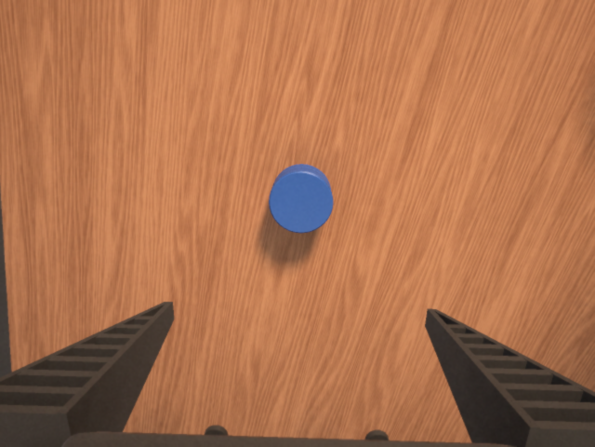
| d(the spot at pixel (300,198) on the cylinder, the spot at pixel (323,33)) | 9 cm |
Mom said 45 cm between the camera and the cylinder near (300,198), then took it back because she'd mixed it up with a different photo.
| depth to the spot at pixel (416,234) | 24 cm |
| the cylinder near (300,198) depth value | 21 cm |
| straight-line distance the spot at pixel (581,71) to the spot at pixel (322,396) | 27 cm |
